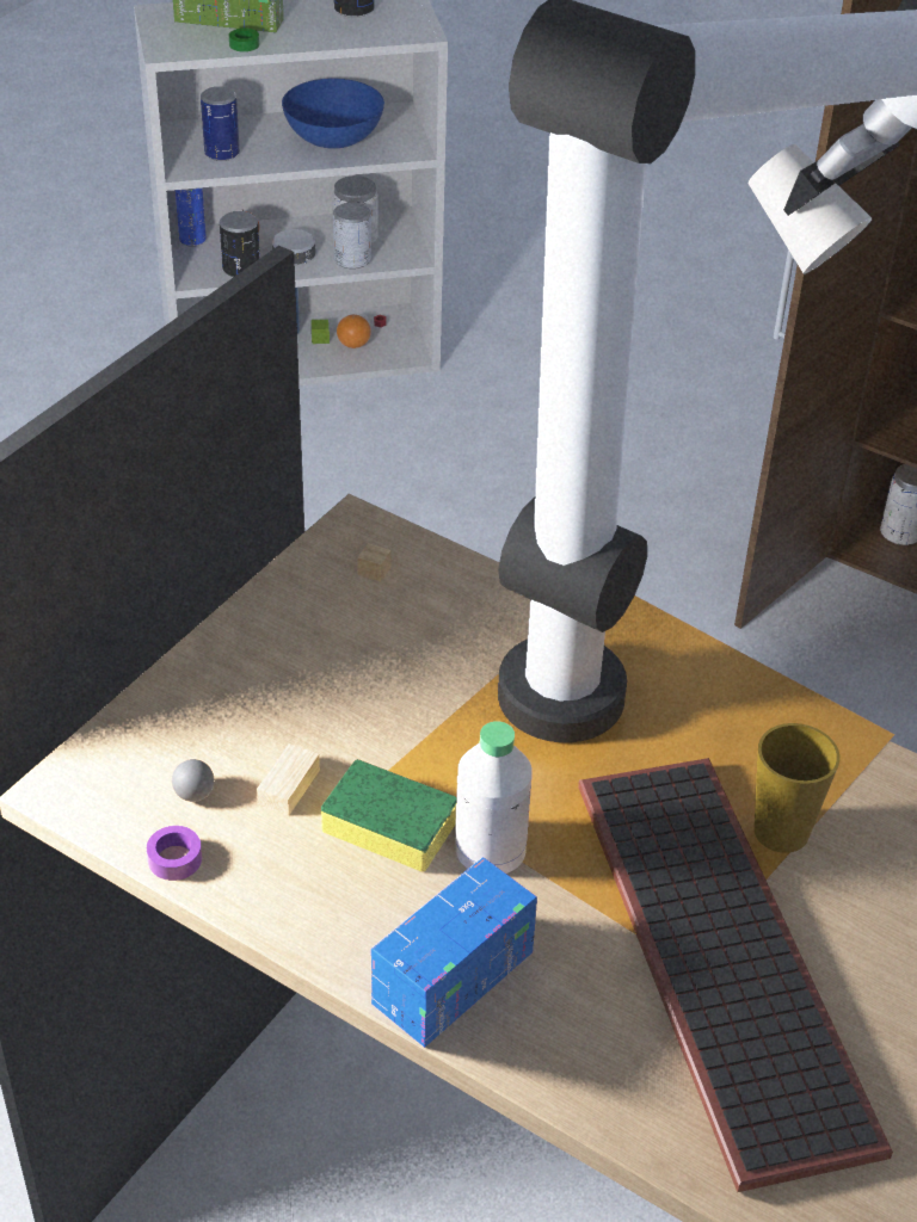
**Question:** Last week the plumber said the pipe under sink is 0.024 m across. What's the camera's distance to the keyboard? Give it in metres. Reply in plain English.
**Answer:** Roughly 1.6 m from the viewpoint.

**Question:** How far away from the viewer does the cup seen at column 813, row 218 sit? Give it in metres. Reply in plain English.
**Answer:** About 1.88 m from the camera.

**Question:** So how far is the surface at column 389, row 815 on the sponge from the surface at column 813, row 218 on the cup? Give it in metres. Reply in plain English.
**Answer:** Just about 0.74 m.

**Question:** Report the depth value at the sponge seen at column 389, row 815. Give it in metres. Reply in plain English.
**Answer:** I'd say 1.7 m.

